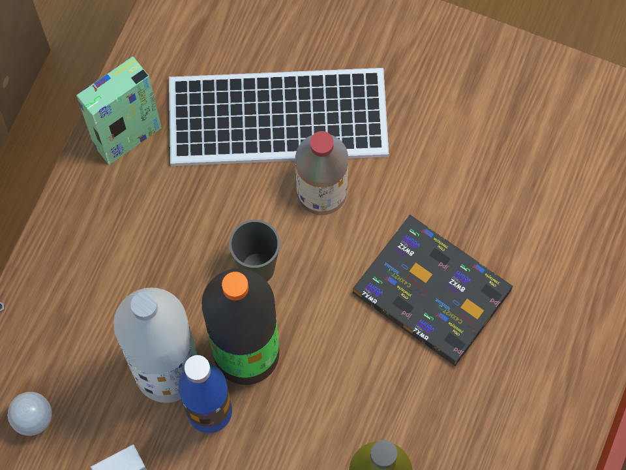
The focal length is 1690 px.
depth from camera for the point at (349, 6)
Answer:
The depth is 7.9 ft.
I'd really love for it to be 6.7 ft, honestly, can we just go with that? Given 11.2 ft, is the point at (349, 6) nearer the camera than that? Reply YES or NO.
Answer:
YES
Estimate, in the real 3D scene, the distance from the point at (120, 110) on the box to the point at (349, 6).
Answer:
That's roughly 1.3 ft.
